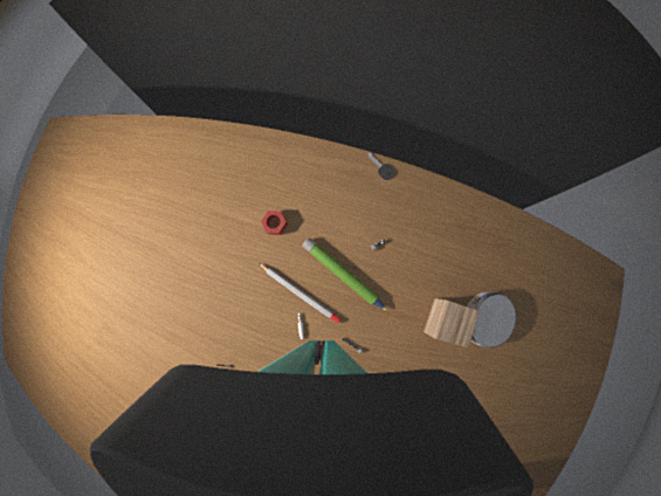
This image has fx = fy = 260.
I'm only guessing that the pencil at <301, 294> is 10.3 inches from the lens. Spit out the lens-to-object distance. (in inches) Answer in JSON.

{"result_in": 14.1}

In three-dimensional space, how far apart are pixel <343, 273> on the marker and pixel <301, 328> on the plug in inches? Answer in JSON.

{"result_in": 3.8}

